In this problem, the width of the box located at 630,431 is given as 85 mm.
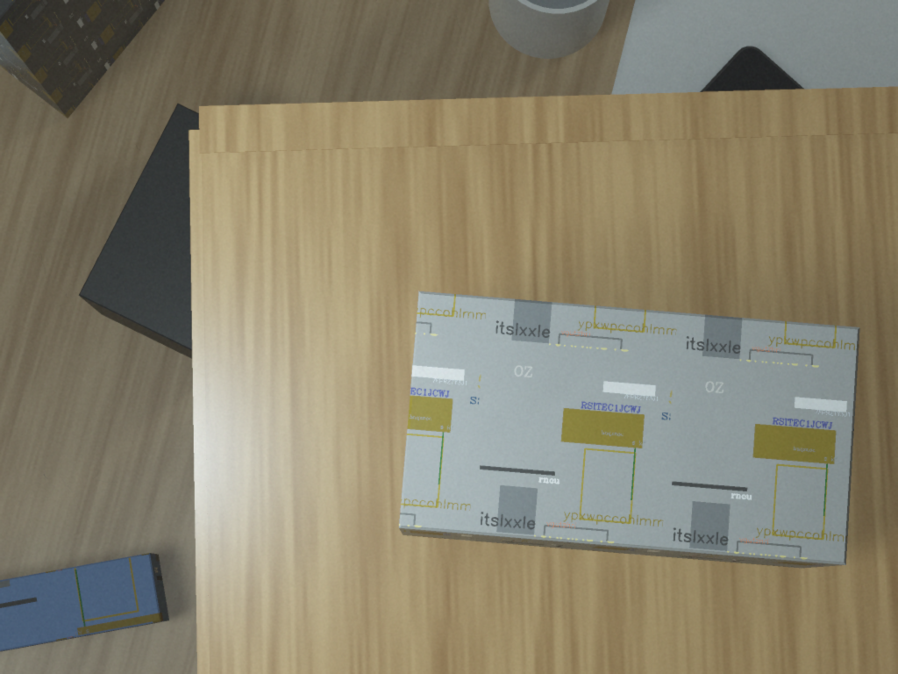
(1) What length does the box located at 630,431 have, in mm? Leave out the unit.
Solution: 152
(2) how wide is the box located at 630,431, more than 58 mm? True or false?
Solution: true
